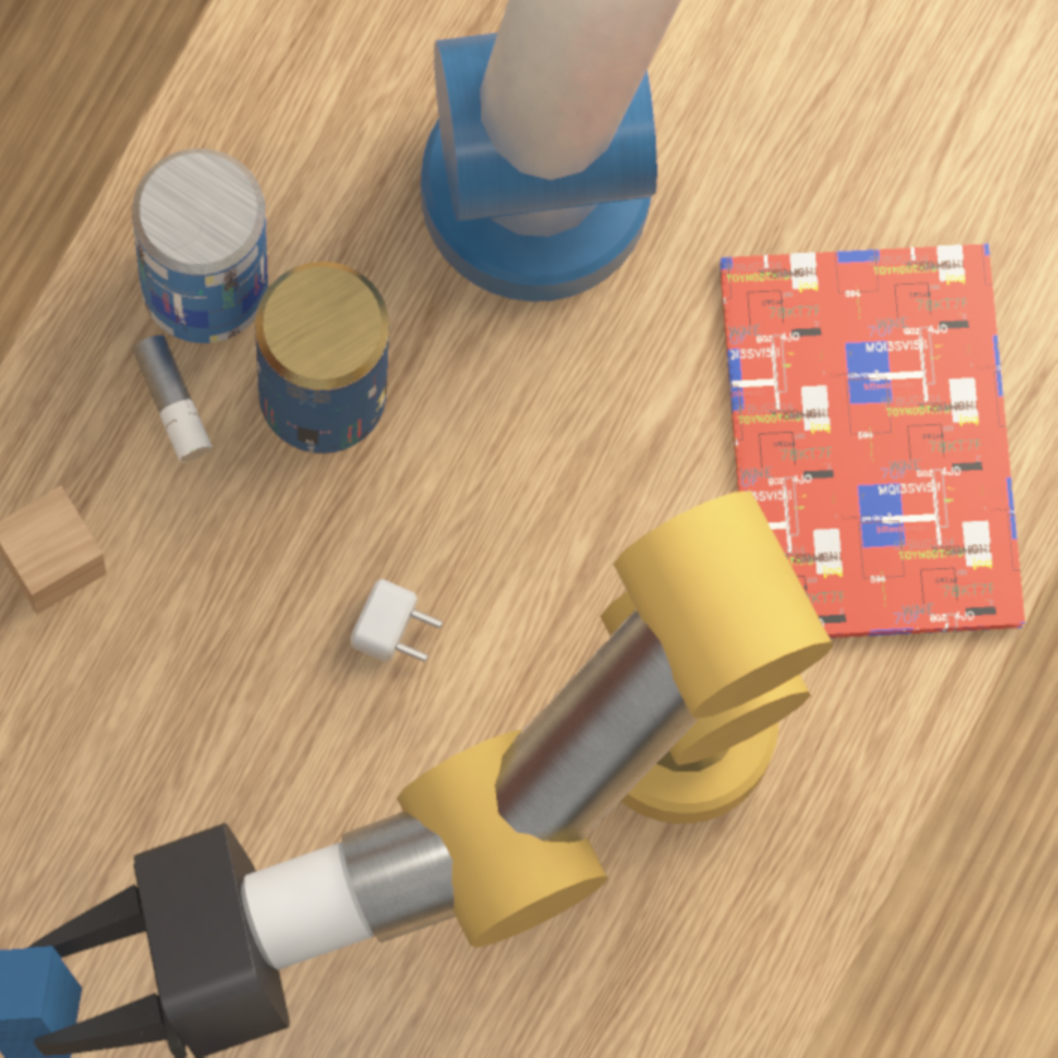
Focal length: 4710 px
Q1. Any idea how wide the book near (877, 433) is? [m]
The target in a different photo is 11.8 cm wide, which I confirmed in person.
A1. 0.14

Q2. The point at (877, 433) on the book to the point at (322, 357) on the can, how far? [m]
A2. 0.31

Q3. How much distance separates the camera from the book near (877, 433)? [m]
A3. 2.42

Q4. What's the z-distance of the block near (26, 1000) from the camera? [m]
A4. 2.22

